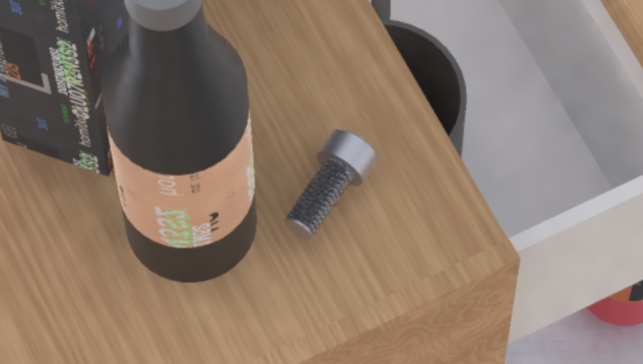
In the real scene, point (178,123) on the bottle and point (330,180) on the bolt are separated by 15.1 centimetres, point to point.
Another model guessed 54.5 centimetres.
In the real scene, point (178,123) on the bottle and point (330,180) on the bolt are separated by 15.1 centimetres, point to point.
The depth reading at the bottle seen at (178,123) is 108.9 centimetres.
